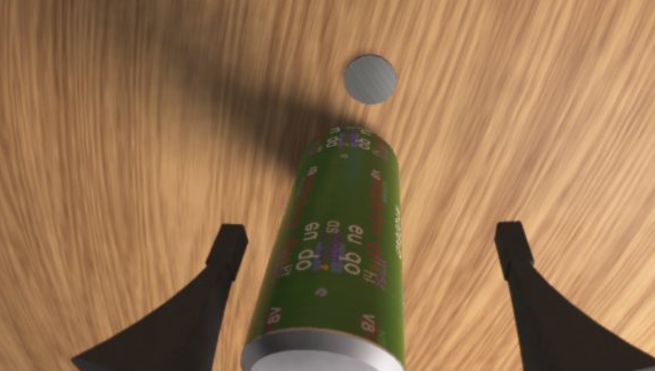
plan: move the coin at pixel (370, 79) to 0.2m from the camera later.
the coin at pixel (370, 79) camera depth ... 0.208m
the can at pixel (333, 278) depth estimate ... 0.135m
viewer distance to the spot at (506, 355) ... 0.325m
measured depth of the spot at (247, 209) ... 0.266m
